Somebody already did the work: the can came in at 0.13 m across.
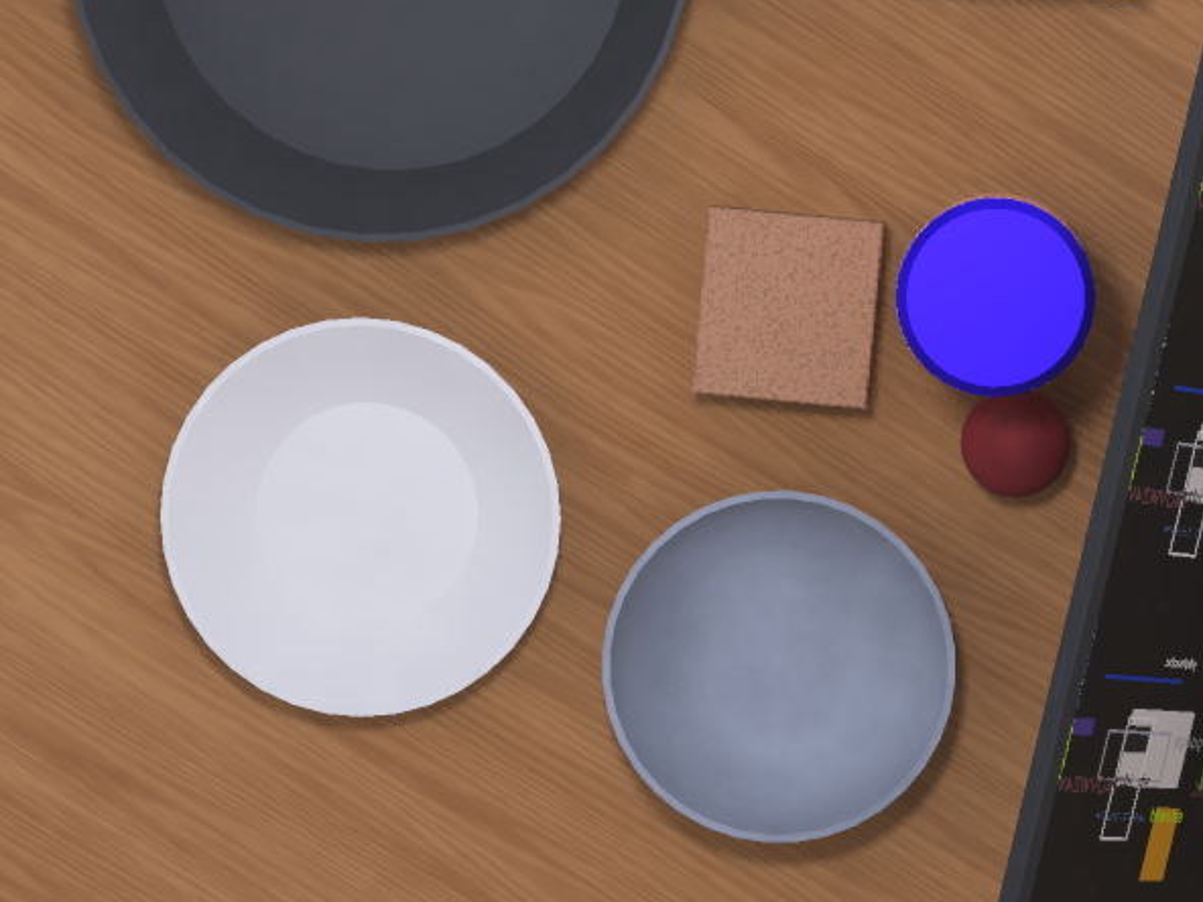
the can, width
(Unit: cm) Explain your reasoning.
Actual size ≈ 13.0 cm, as given
There's nothing to calculate: the width is 13.0 cm.
